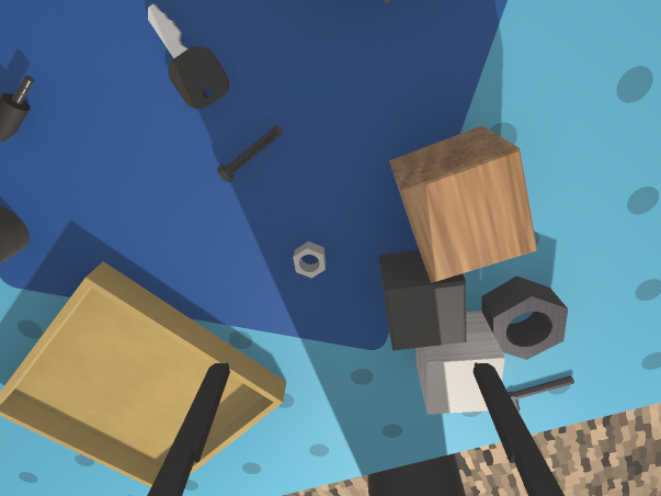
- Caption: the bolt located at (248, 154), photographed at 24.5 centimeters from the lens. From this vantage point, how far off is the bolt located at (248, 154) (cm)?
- 24.5 cm
